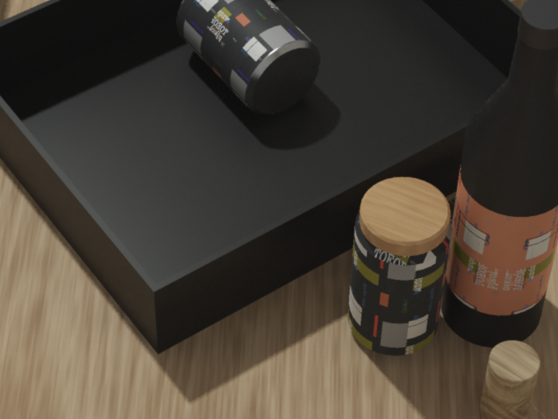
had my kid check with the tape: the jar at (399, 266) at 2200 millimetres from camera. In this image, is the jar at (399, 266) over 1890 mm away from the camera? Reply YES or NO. YES.
